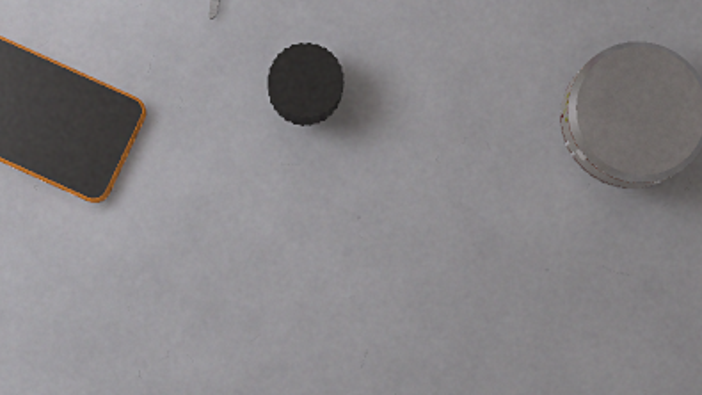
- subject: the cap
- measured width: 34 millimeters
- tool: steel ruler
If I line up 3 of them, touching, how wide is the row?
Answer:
102 millimeters
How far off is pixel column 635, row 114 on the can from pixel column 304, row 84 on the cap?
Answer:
about 150 millimeters
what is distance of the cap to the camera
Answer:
about 700 millimeters
